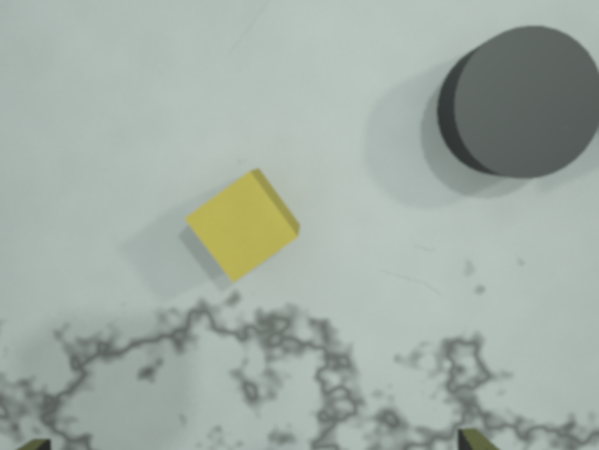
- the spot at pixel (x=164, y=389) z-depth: 16.2 cm
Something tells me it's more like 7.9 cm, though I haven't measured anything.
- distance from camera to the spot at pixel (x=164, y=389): 16.2 cm
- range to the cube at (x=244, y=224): 13.2 cm
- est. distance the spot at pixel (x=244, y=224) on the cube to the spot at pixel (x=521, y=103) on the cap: 7.9 cm
